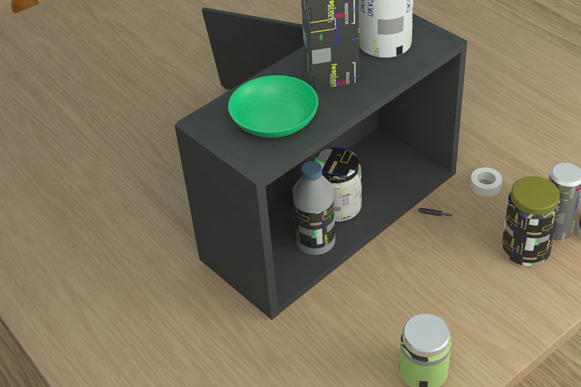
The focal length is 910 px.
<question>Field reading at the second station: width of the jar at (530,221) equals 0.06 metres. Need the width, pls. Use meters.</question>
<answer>0.06 metres</answer>
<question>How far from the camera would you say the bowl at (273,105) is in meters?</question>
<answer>about 1.03 metres</answer>
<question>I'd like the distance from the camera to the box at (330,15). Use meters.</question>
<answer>about 1 metre</answer>
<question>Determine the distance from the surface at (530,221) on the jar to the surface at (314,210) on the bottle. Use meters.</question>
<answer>about 0.26 metres</answer>
